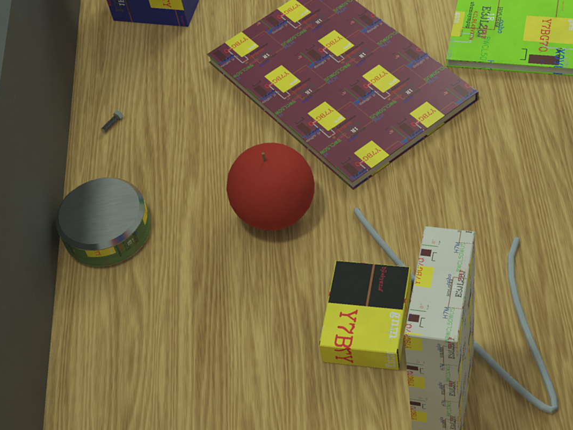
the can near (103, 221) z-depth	41 inches.
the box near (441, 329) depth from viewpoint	30 inches.
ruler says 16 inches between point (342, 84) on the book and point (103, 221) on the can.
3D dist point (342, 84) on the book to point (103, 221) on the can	16 inches.
